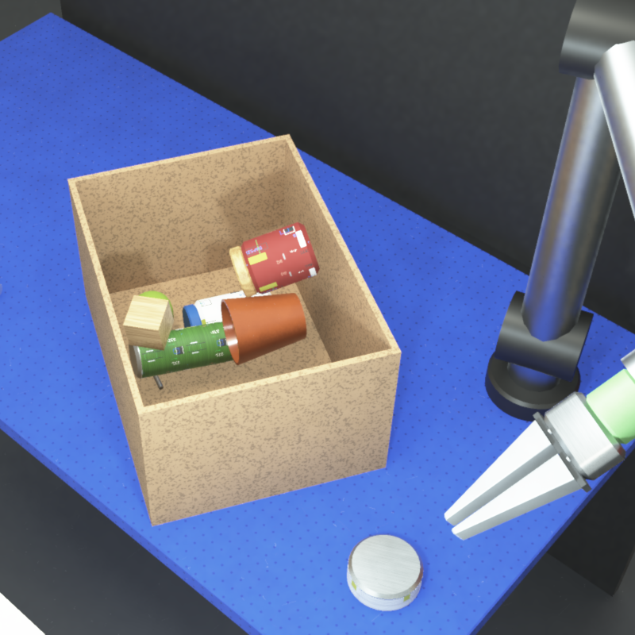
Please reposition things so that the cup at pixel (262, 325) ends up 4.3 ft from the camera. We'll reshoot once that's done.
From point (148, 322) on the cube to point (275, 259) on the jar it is 0.6 ft.
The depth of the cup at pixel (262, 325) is 4.7 ft.
